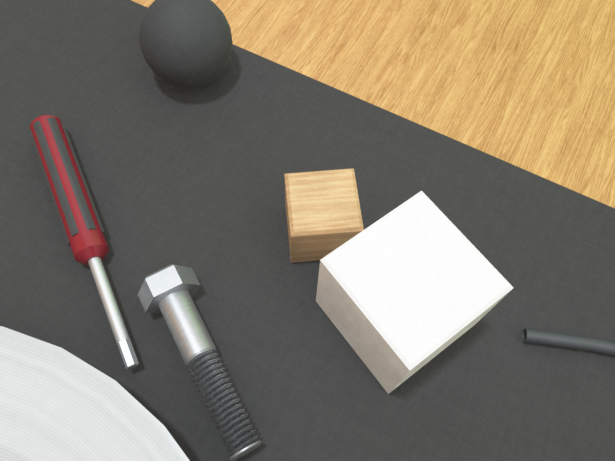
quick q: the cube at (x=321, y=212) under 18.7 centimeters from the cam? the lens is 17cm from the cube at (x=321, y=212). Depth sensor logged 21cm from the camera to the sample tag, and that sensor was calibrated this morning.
Yes
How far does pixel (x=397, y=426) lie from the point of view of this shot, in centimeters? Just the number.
16.5
